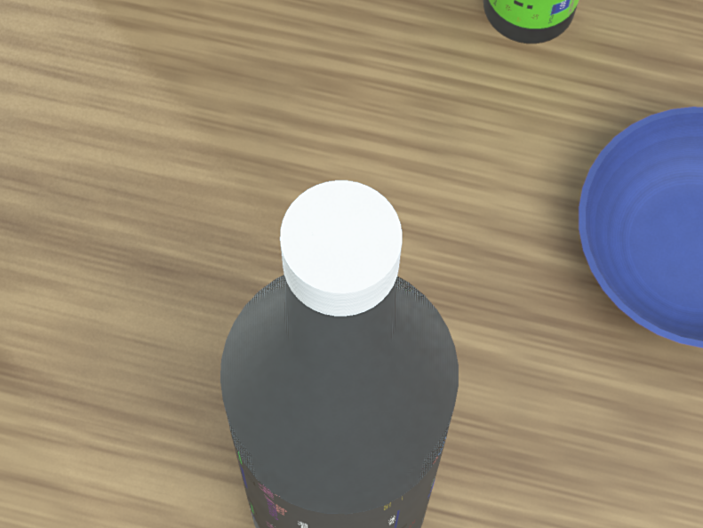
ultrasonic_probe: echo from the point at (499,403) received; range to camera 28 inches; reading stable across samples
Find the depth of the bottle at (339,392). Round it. Relative to the camera, the bottle at (339,392) sits at a depth of 18 inches.
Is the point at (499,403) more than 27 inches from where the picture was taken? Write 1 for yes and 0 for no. 1
